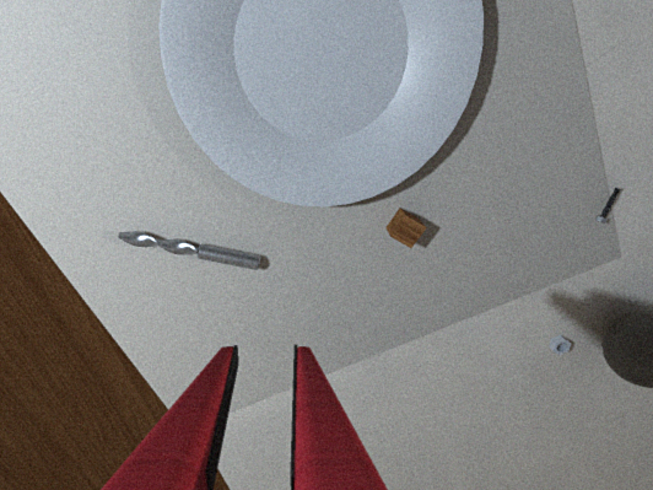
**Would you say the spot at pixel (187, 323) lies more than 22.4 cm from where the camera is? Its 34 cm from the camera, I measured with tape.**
yes

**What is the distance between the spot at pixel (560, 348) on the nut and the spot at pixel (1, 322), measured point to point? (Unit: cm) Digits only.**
132.6

